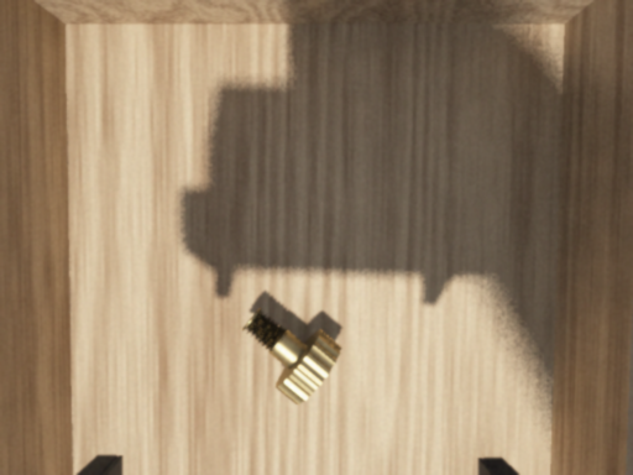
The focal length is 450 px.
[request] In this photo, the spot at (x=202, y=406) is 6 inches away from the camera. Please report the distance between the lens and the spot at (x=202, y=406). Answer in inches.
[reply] It's 6 inches.
